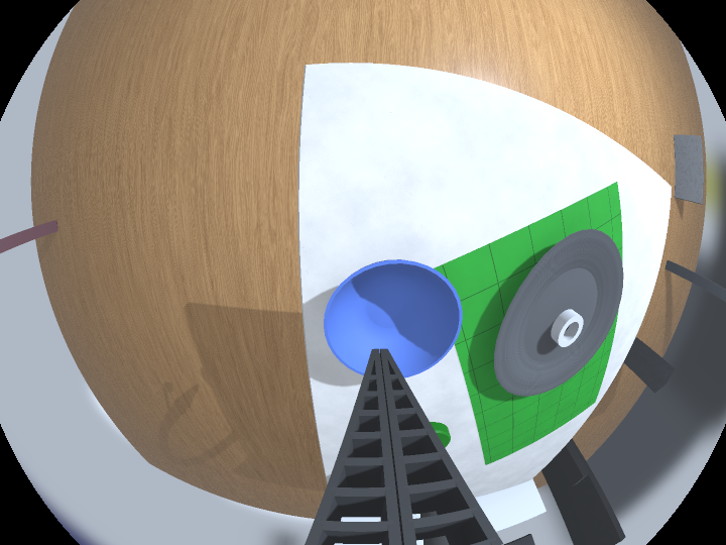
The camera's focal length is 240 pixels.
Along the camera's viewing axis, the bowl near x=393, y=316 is 26 cm out.
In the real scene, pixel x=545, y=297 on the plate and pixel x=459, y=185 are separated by 18 cm, point to point.
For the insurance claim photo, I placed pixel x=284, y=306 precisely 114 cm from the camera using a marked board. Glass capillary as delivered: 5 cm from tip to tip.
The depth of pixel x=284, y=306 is 114 cm.
